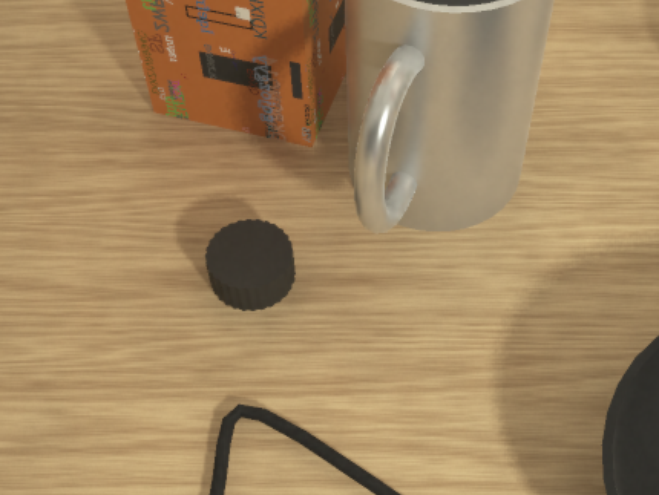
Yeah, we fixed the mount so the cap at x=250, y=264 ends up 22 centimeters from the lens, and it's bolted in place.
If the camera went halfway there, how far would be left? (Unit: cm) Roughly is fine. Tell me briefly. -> That would be 11 centimeters.
